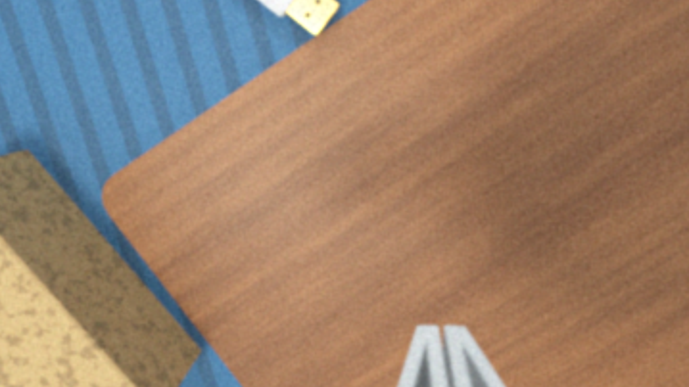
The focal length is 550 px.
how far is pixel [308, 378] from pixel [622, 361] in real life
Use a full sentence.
From pixel [622, 361] to pixel [308, 378] it is 11.3 centimetres.

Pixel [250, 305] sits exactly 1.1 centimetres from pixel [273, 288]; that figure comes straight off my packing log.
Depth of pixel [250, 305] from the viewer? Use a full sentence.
Measured from the camera, pixel [250, 305] is 21 centimetres away.

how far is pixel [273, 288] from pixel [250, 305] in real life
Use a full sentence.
A string stretched from pixel [250, 305] to pixel [273, 288] would measure 1.1 centimetres.

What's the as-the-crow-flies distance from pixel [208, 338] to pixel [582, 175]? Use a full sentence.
As the crow flies, pixel [208, 338] to pixel [582, 175] is 15 centimetres.

